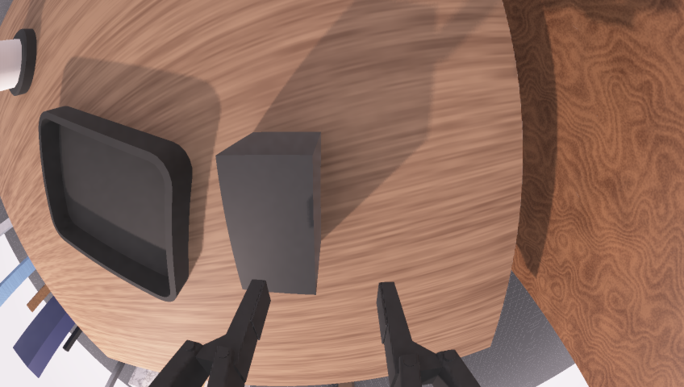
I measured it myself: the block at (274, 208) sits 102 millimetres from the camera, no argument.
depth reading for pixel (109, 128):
117 millimetres
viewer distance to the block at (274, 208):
102 millimetres
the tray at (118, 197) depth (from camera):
150 millimetres
